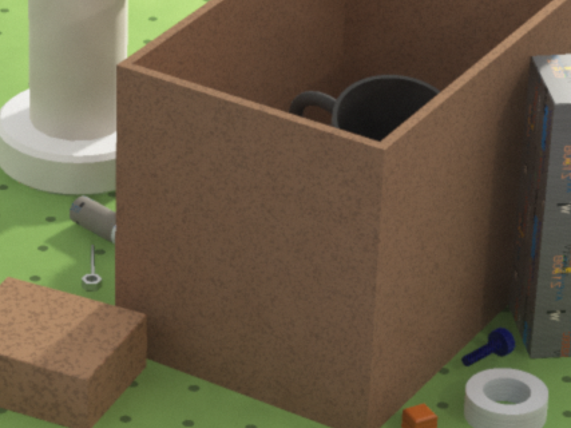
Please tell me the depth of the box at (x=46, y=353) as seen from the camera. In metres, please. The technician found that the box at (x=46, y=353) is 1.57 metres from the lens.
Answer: 1.57
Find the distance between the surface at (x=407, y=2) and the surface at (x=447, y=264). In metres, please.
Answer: 0.2
